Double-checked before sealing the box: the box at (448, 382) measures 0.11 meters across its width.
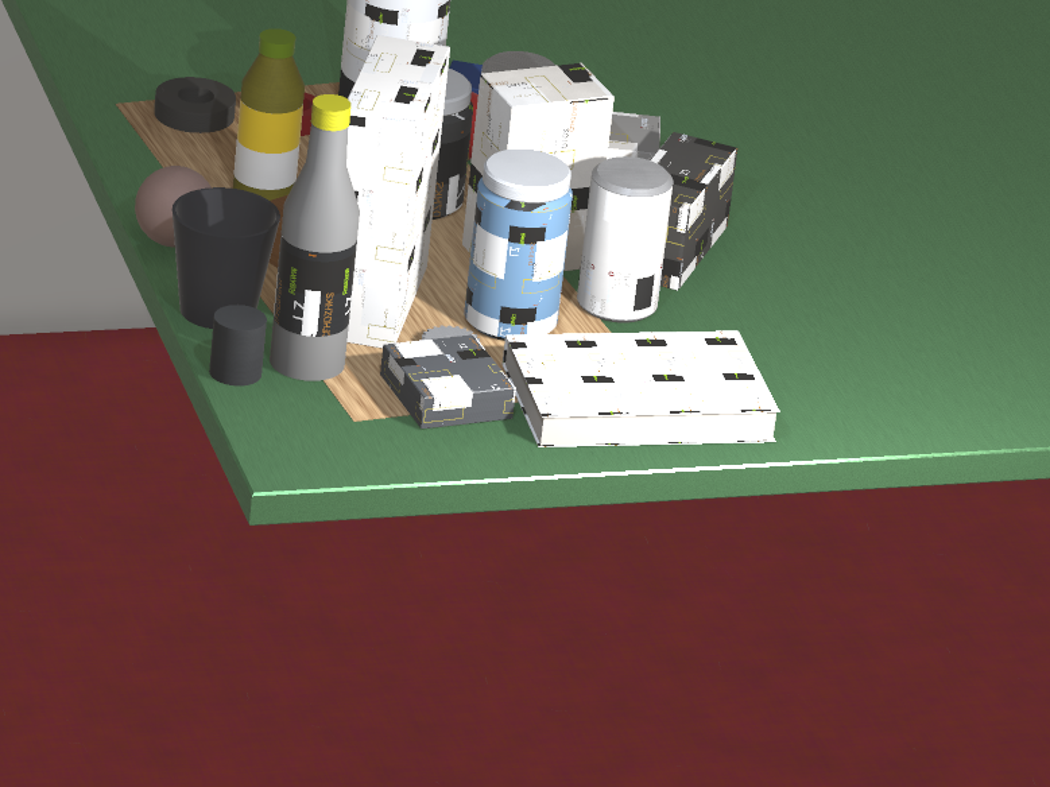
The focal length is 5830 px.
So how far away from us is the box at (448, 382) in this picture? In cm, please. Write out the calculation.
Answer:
True span ~ 11.0 cm, as given
Edge pixels: (391, 388), (504, 375)
Apparent span = sqrt((504 - 391)**2 + (388 - 375)**2) = 114 px
Distance from the camera = focal length * true span / apparent span = 5830 * 11.0 / 114 = 562.5 cm
